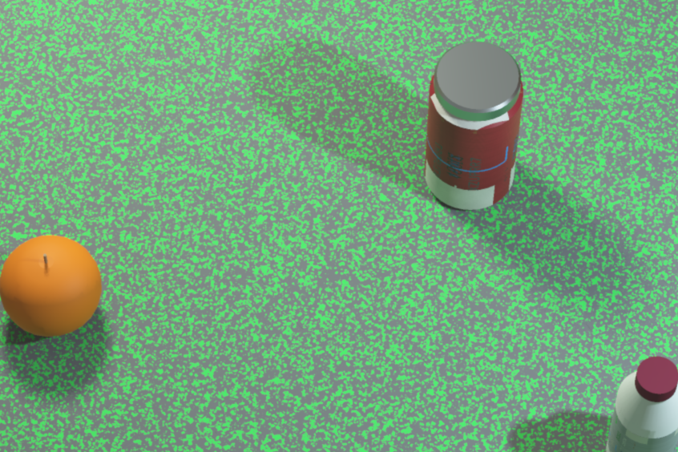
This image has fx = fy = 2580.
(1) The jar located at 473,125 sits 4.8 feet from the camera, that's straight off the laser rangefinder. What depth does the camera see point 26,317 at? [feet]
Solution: approx. 4.8 feet
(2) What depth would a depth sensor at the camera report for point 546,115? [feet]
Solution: approx. 5.2 feet
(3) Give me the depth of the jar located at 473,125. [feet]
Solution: 4.8 feet
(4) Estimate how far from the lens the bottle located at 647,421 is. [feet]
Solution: approx. 4.6 feet
